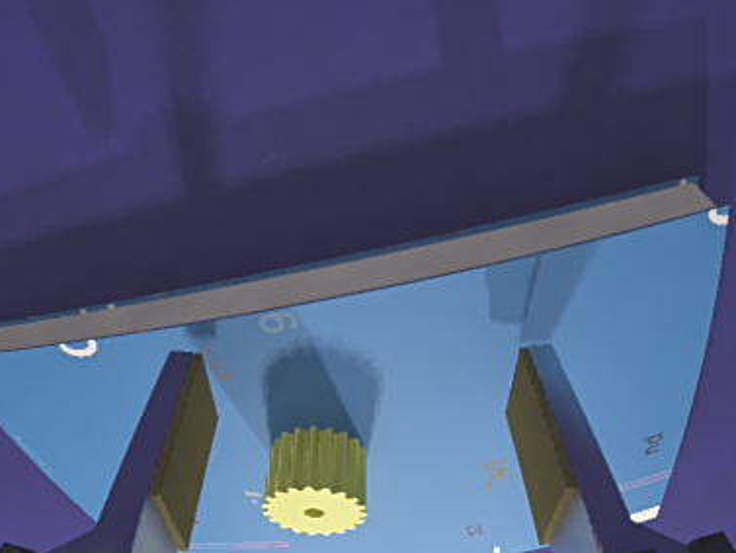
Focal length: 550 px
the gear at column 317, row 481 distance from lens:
0.14m
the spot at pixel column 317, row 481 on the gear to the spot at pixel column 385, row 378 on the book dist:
0.03m
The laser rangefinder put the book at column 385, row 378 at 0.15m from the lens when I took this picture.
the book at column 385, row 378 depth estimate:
0.15m
